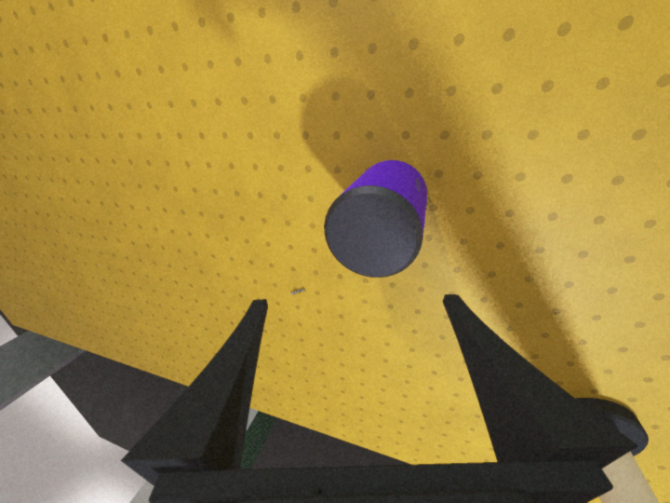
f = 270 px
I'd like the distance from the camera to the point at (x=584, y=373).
Roughly 12.1 in.

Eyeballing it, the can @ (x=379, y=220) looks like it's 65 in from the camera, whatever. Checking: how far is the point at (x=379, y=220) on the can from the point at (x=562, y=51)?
Somewhere around 7.3 in.

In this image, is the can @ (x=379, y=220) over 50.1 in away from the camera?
no

